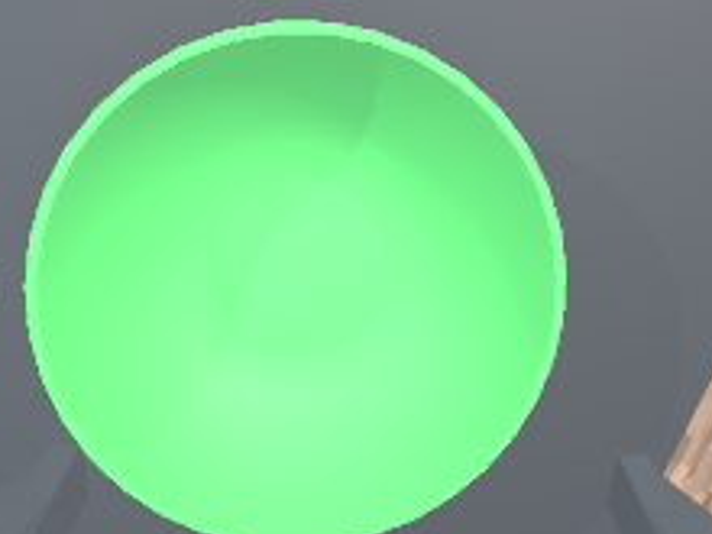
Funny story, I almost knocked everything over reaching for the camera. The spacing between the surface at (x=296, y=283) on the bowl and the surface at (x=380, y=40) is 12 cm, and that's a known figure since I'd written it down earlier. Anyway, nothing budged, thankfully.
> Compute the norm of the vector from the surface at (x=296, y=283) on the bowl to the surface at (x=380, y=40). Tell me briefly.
12 cm
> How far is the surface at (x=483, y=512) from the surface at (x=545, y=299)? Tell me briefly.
Straight line: 13.8 cm.
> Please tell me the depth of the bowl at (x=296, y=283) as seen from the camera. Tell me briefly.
36.7 cm from the camera.
